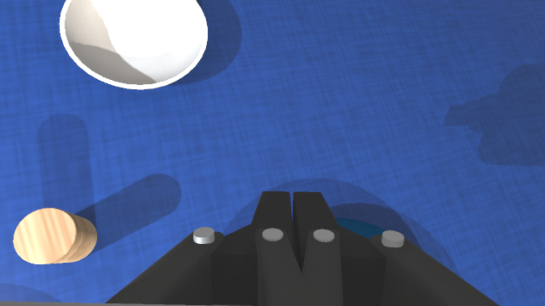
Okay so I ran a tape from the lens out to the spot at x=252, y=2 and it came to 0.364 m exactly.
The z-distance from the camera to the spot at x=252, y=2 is 0.364 m.
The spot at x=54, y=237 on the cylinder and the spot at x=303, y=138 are 0.218 m apart.
